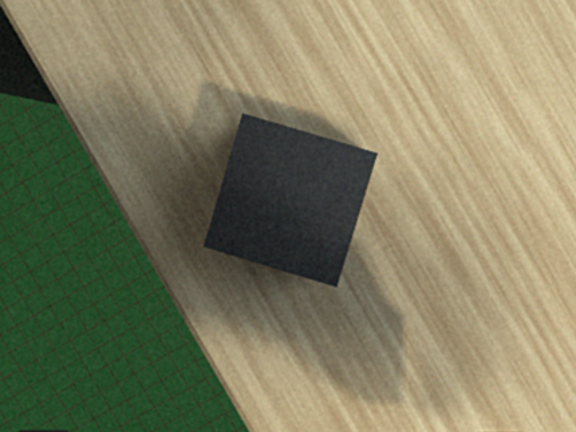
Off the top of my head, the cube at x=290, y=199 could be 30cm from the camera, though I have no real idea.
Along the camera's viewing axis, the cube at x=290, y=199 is 14.7cm out.
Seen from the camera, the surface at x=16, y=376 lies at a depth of 106.7cm.
